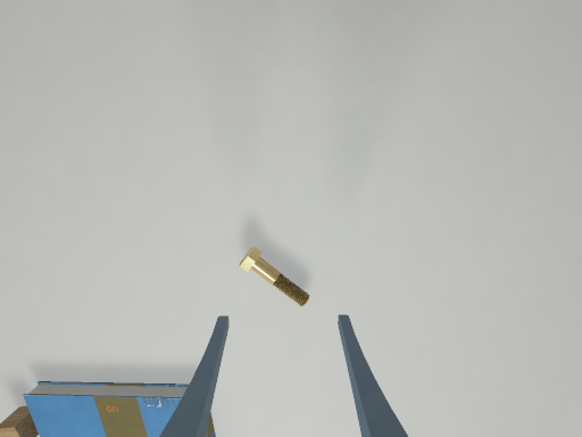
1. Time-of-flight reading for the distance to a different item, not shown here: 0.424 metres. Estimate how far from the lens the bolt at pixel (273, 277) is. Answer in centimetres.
Around 19 cm.
